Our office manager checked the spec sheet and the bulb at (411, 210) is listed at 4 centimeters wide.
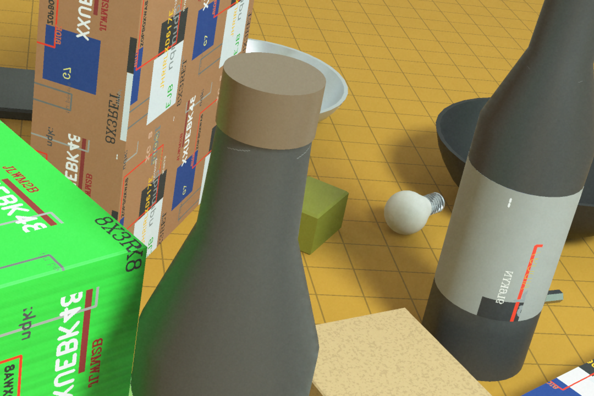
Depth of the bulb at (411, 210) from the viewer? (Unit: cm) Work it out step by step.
Actual size = 4.0 cm (as stated)
Edge pixels: (390, 227), (426, 194)
Size in pixels = √((426 - 390)² + (227 - 194)²) = 49 px
Focal length ≈ 1110 px
Distance = focal length × actual size / size in pixels = 1110 × 4.0 / 49 = 90.6 cm
